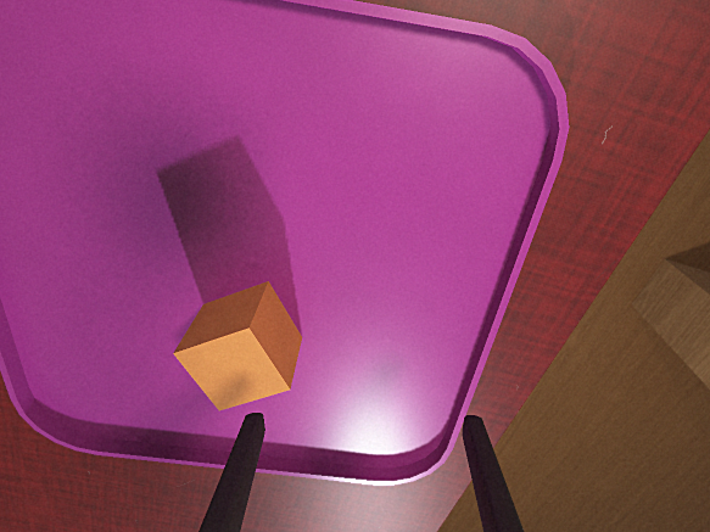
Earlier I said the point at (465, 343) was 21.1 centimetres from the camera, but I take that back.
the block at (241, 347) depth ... 19.3 centimetres
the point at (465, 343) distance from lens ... 23.7 centimetres
